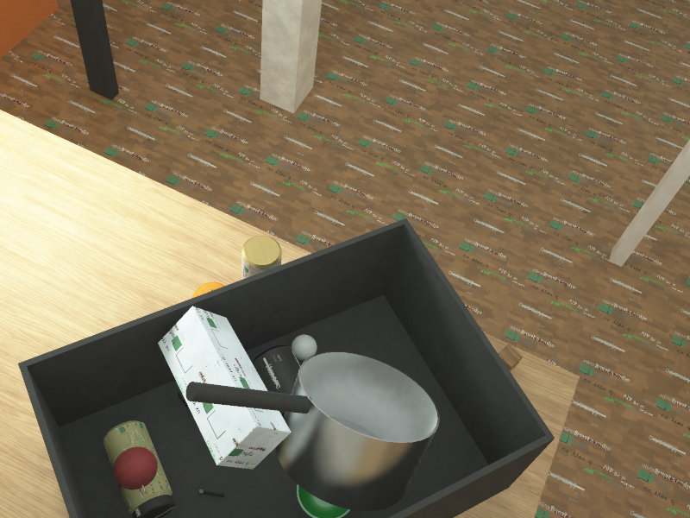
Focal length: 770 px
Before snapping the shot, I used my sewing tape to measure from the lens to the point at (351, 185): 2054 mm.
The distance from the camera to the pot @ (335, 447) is 733 mm.
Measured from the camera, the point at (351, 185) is 2054 mm away.
